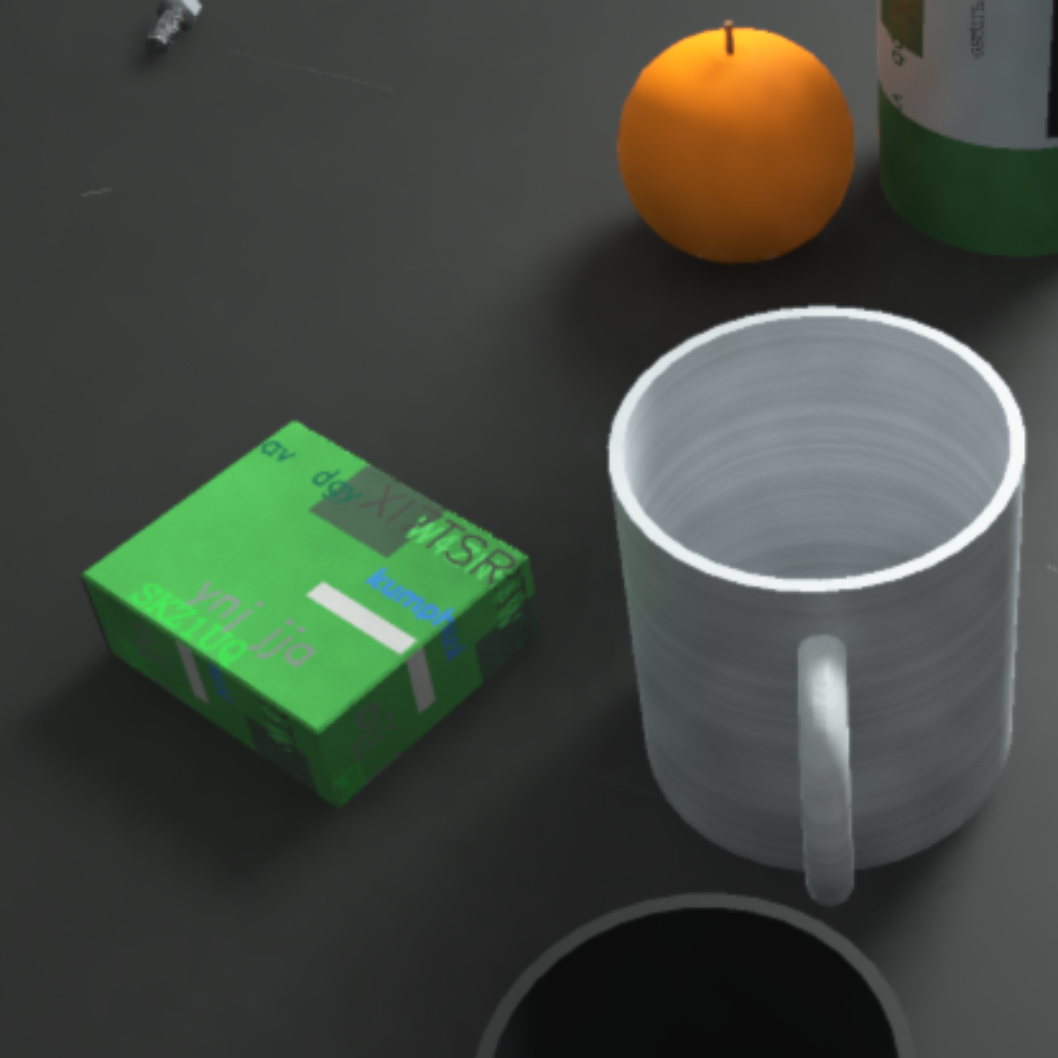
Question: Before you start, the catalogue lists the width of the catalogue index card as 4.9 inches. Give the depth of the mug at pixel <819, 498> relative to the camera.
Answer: 21.4 inches.

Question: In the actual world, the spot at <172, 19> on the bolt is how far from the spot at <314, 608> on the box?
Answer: Approximately 12.6 inches.

